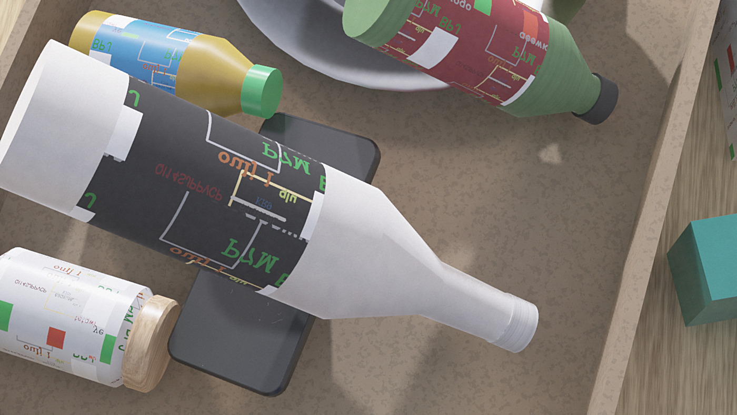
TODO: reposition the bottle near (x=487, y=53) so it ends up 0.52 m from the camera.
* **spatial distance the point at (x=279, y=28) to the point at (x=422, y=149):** 0.121 m
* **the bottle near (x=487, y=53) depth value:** 0.698 m
